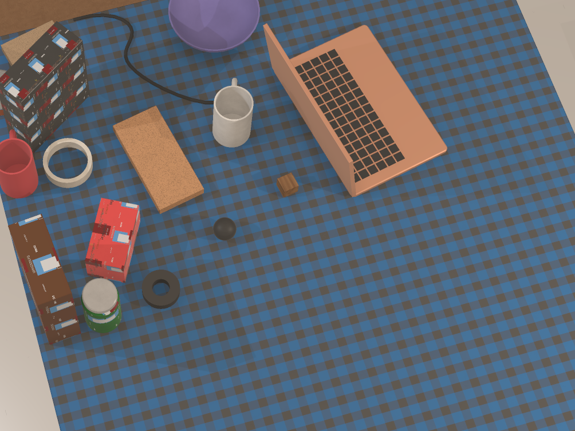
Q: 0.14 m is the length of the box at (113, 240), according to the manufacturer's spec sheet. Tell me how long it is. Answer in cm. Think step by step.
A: Real span ≈ 14.0 cm (as stated)
Answer: 14.0 cm
